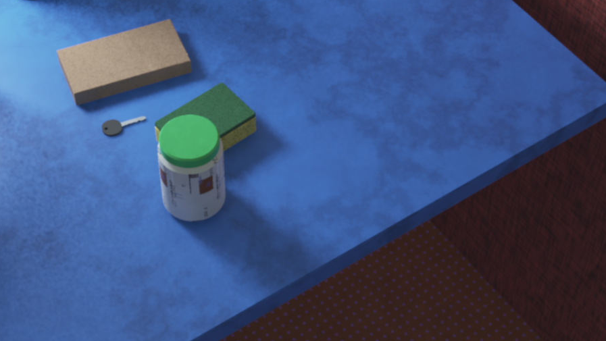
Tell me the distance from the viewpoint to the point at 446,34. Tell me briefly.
160 centimetres from the camera.
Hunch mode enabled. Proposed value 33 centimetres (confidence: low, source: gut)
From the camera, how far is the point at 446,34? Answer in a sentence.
The depth is 160 centimetres.
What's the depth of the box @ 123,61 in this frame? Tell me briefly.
Roughly 153 centimetres.
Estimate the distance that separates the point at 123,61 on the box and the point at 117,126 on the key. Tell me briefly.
approx 9 centimetres
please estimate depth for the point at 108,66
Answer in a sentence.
It's roughly 153 centimetres from the lens.
